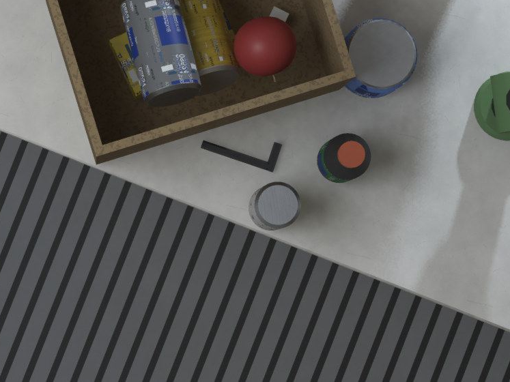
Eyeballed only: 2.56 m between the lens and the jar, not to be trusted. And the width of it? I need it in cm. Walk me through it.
Distance ≈ 332.8 cm
Opposite edges: (350, 58), (417, 57)
Size in pixels = √((417 − 350)² + (58 − 57)²) = 67 px
Focal length ≈ 2930 px
True size = distance × size in pixels ÷ focal length = 332.8 × 67 ÷ 2930 = 7.6 cm
